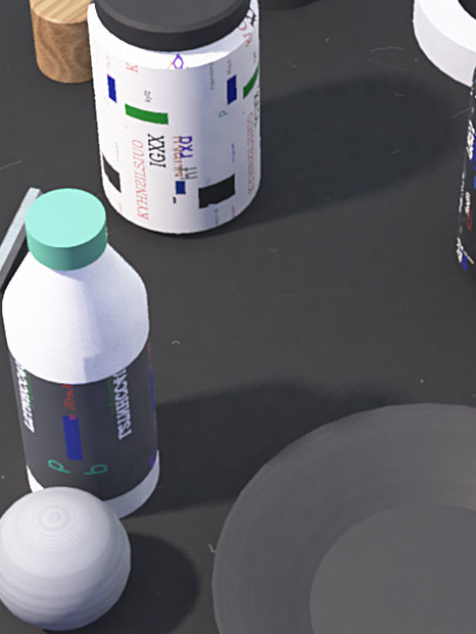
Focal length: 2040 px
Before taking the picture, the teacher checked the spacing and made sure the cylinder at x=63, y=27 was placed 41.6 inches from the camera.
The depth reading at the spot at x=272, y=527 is 34.6 inches.
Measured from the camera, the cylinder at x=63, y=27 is 41.6 inches away.
